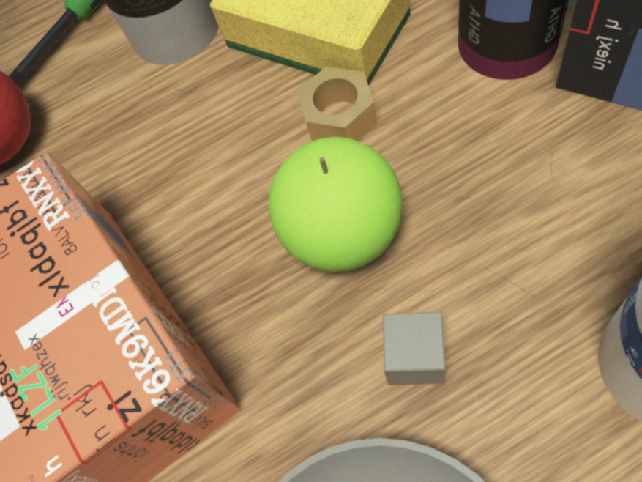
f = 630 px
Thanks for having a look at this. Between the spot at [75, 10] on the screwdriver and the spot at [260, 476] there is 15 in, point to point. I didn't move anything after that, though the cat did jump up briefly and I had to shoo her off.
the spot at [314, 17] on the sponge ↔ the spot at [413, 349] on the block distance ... 9 in
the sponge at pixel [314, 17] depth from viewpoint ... 16.5 in
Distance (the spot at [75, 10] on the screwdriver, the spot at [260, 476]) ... 15 in
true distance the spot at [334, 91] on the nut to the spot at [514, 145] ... 4.9 in
